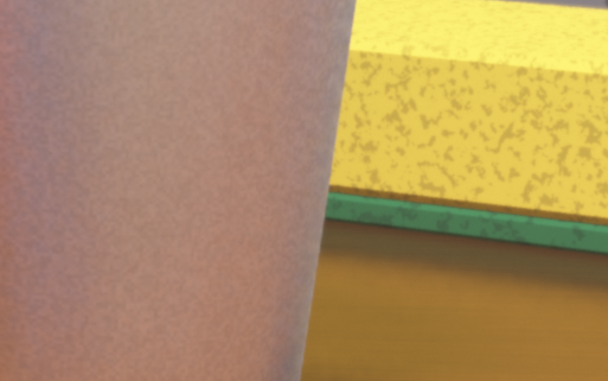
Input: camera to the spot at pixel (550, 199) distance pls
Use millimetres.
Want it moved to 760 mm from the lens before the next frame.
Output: around 650 mm
